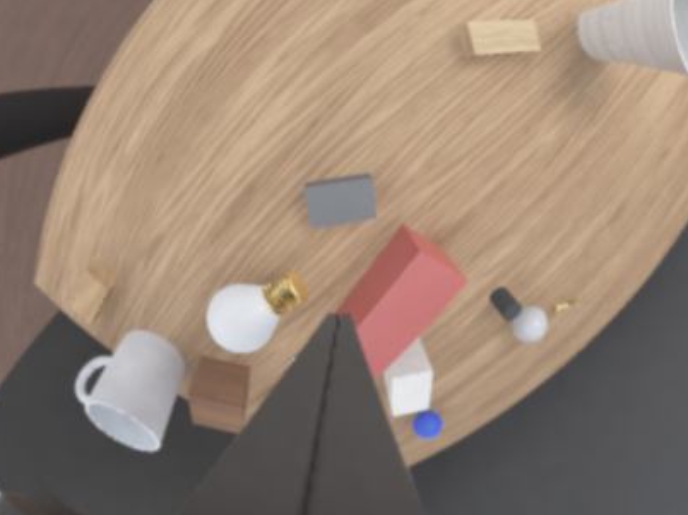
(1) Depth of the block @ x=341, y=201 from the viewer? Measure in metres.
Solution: 0.207
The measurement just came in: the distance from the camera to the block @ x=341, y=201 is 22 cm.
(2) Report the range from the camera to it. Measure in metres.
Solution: 0.22
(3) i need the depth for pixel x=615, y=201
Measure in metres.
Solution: 0.256
